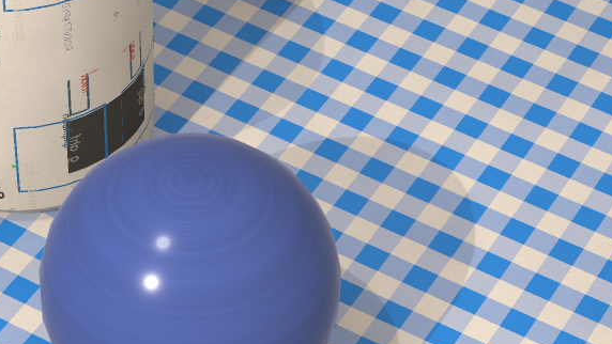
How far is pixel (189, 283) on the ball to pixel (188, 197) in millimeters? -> 19 mm.
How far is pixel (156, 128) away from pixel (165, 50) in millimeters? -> 29 mm.
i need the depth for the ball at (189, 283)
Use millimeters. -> 480 mm.
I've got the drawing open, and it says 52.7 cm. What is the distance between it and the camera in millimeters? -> 527 mm.
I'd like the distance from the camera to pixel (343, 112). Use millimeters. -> 659 mm.
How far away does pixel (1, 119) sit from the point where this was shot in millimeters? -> 596 mm.
